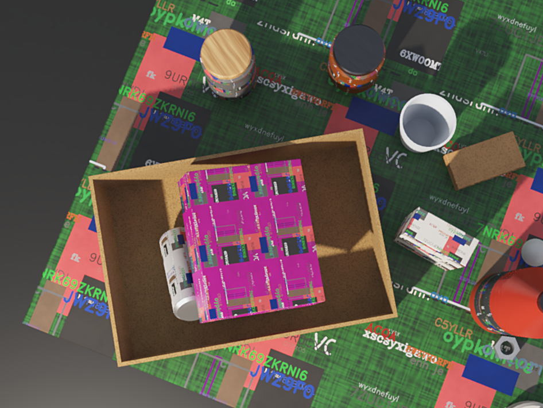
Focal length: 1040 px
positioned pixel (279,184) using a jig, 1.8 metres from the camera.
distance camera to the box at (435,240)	1.76 metres.
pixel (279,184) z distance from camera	1.8 metres.
